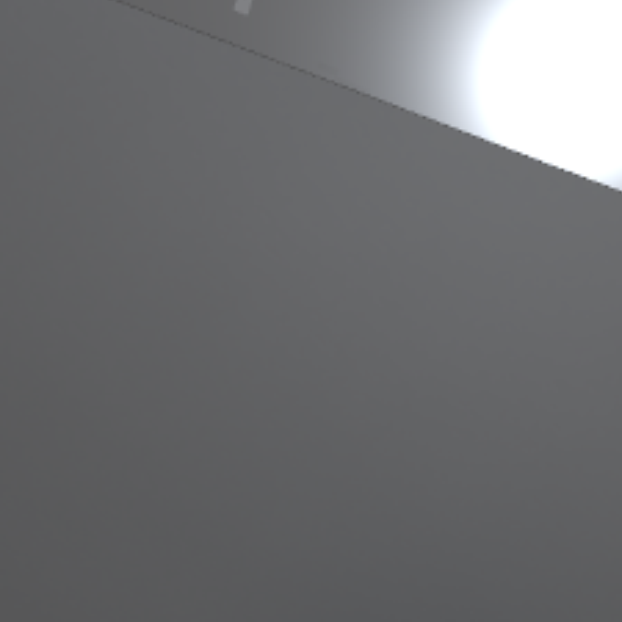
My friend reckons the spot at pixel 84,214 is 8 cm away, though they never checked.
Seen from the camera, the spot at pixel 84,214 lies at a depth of 10 cm.
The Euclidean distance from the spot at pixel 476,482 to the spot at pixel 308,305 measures 2 cm.
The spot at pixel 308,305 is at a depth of 10 cm.
